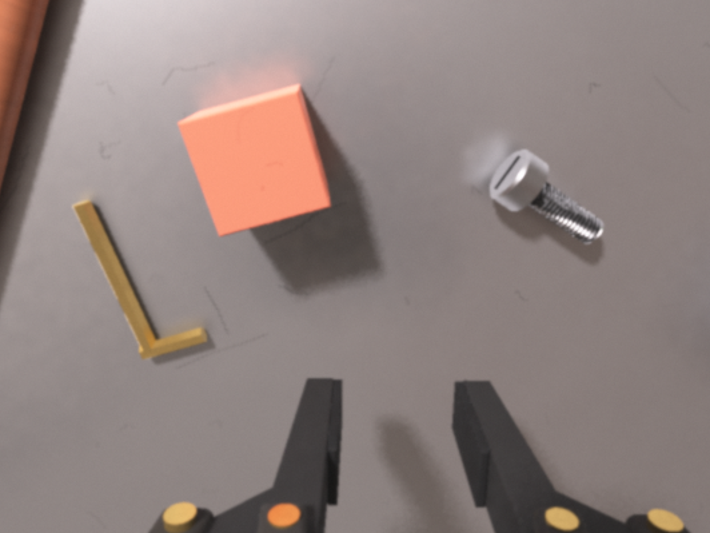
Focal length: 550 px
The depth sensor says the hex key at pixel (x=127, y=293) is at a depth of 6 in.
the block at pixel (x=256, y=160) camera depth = 5 in
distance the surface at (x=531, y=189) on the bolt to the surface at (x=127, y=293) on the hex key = 4 in
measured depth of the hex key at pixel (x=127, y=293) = 6 in
